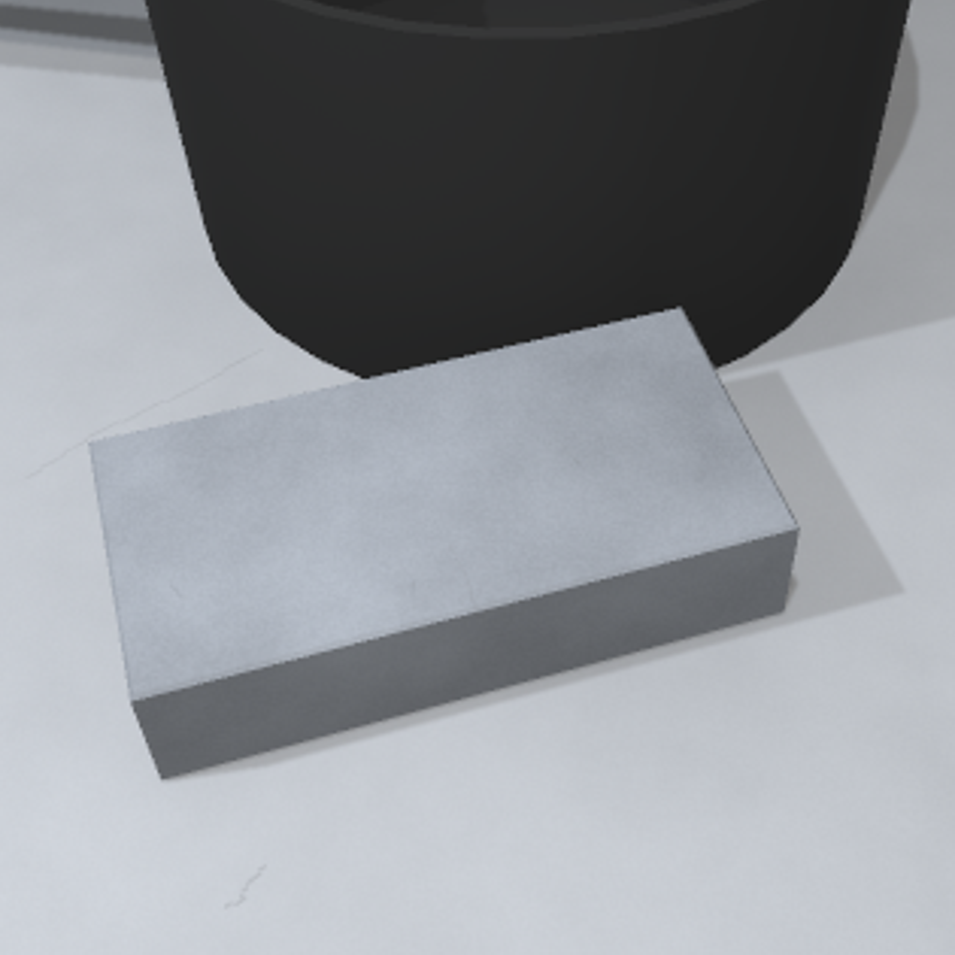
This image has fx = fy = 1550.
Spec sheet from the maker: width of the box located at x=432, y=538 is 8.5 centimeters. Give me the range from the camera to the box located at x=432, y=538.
36.2 centimeters
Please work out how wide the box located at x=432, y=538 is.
8.5 centimeters
